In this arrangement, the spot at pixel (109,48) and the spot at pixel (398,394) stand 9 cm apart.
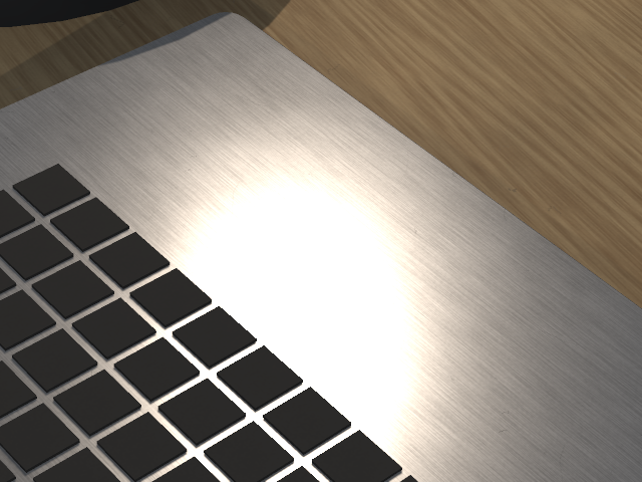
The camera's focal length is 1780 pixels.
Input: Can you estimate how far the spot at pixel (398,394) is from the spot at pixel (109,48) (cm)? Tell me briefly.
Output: Using the given value, 9 cm.
